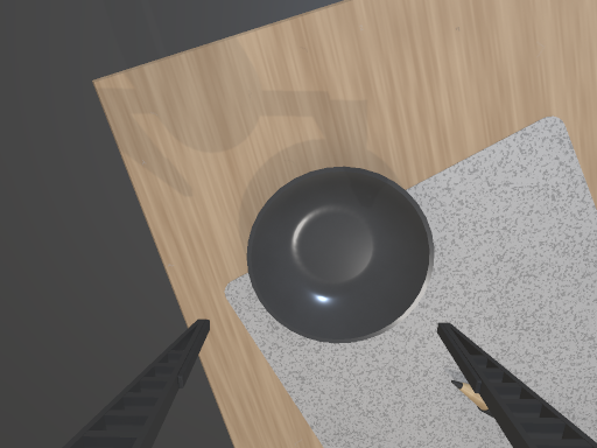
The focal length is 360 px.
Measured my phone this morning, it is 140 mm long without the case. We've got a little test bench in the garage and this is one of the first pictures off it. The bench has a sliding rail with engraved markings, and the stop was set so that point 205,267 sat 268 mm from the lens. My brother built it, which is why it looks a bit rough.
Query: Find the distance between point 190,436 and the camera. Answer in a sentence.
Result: It's 1408 mm away.
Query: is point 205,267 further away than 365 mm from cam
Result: Nope
